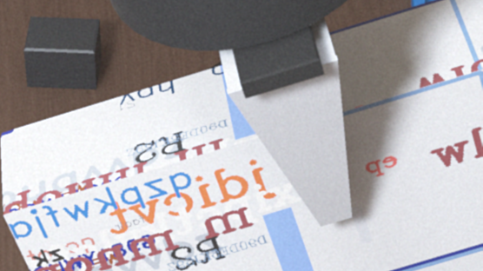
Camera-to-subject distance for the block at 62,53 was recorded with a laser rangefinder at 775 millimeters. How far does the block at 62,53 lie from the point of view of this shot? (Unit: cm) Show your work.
Distance = 77.5 cm (your figure)
There's nothing to calculate: the depth is 77.5 cm.
